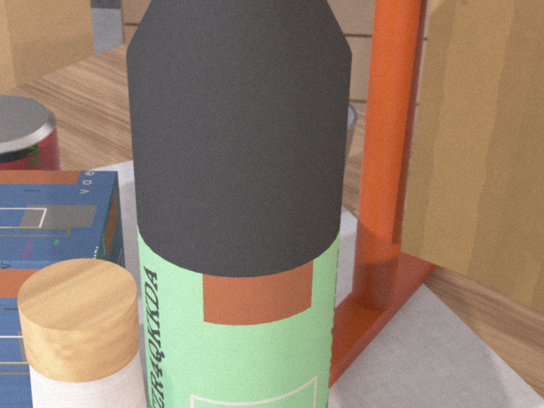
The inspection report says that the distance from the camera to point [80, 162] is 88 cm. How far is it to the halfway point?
44 cm
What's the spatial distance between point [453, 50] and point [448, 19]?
1.8 cm
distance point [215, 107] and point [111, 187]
16.5 cm
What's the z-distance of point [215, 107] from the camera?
38.8 cm
